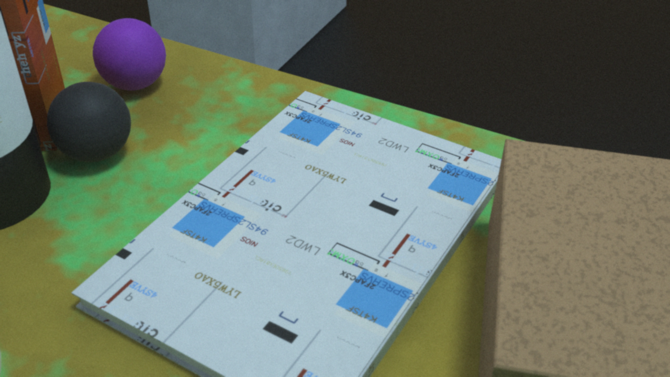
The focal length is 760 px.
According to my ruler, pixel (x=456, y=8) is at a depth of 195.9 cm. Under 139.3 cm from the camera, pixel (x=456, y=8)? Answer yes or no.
no
